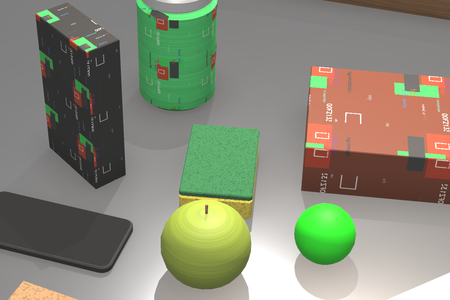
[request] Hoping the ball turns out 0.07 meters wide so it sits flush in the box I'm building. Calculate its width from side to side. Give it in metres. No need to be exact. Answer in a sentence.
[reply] The physical width of the ball comes out to 0.06 meters.
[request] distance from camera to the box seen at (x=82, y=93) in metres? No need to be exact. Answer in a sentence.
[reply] Relative to the camera, the box seen at (x=82, y=93) sits at a depth of 0.93 meters.
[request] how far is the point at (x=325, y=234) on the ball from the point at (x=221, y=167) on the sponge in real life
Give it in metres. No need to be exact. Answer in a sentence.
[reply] As the crow flies, the point at (x=221, y=167) on the sponge to the point at (x=325, y=234) on the ball is 0.15 meters.
